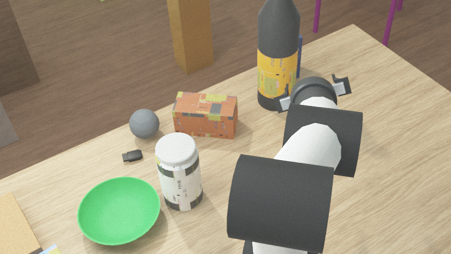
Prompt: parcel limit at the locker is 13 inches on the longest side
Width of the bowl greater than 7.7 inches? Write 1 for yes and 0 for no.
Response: 0

